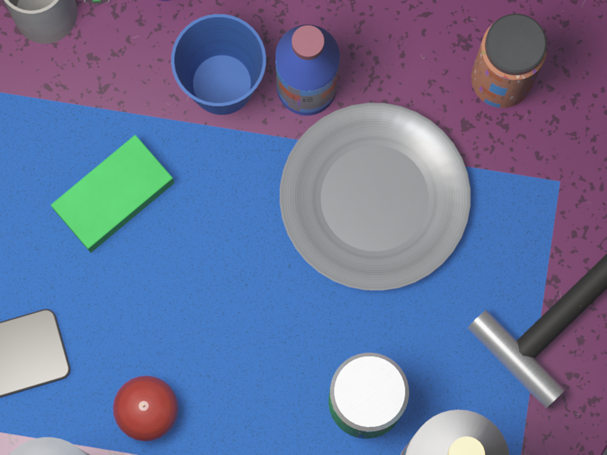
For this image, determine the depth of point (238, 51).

about 208 centimetres

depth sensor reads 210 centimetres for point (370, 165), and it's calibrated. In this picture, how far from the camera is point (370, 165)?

210 centimetres

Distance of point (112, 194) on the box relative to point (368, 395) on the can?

about 34 centimetres

